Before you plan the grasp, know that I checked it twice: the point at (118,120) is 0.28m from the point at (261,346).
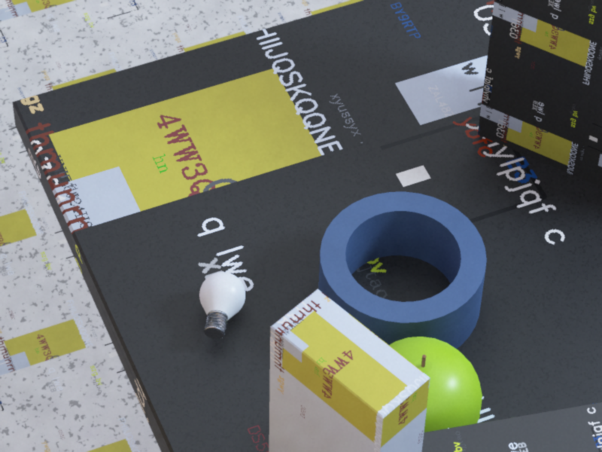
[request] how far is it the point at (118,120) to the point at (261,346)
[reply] 0.28m
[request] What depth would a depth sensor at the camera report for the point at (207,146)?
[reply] about 1.9m
